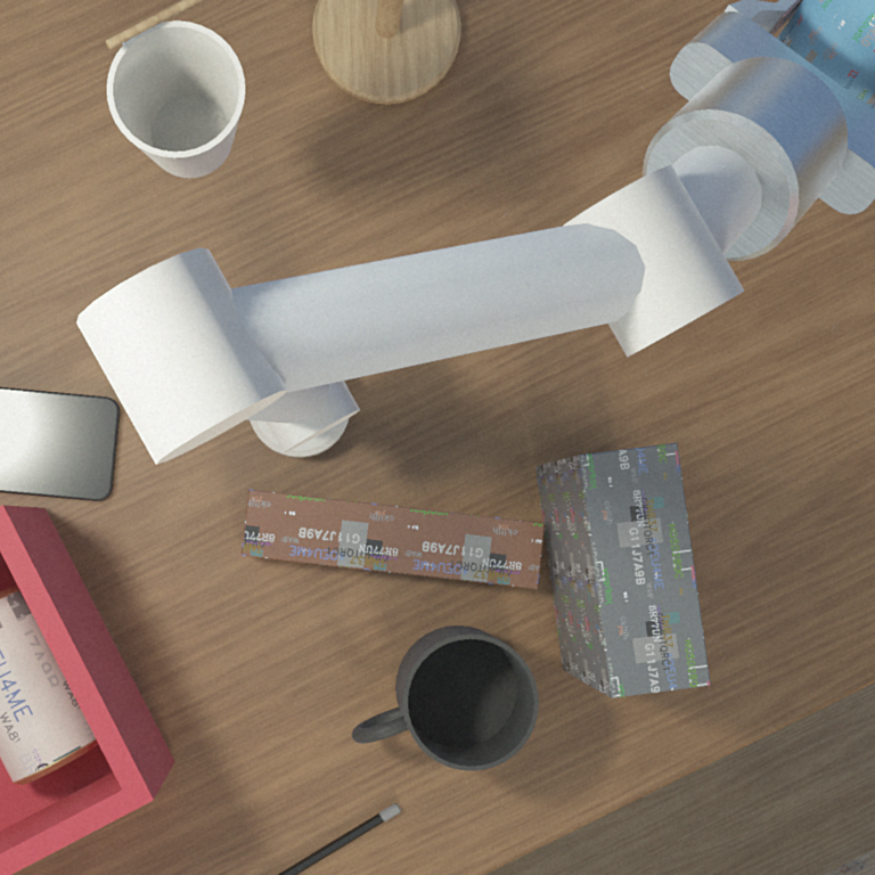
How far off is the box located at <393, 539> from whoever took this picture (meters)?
1.191

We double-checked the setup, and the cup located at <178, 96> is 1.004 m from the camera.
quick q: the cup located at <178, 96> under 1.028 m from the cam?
yes

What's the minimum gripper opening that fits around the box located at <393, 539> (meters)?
0.043

